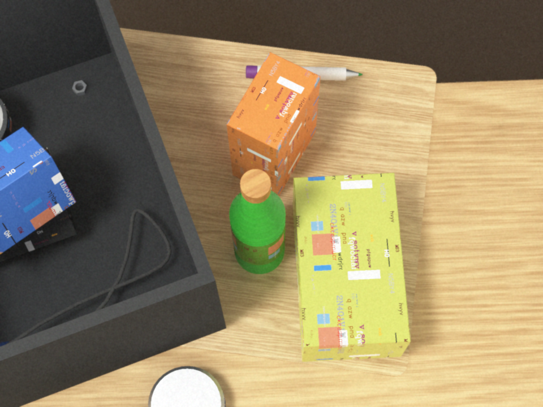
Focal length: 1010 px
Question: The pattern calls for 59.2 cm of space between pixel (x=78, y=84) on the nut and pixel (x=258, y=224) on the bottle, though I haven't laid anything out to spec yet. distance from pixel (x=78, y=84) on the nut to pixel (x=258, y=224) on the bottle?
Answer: I'd say 36.4 cm.

